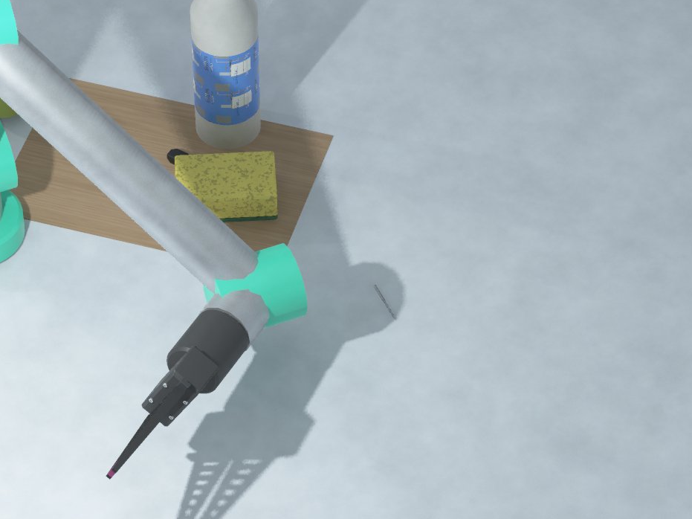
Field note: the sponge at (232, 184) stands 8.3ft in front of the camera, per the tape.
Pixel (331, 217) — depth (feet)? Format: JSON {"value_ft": 8.4}
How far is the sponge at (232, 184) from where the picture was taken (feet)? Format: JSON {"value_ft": 8.3}
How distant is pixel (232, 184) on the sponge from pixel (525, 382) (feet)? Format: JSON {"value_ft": 1}
